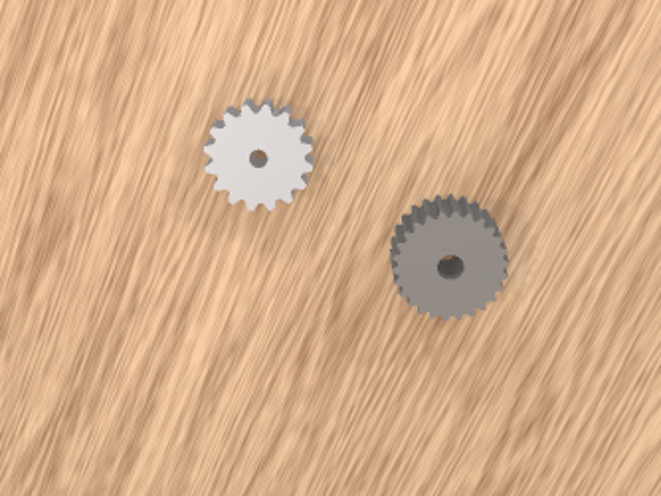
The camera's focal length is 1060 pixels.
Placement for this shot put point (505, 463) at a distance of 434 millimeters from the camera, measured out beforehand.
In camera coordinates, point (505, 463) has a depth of 434 millimeters.
